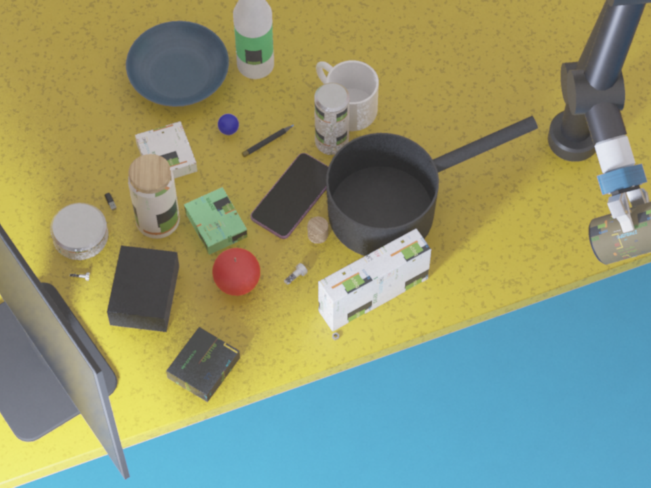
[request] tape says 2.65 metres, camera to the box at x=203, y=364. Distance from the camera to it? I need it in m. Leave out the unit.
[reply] 2.65
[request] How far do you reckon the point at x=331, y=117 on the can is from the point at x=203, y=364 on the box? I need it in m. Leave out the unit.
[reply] 0.43
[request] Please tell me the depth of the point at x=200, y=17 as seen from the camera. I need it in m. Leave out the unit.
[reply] 2.98
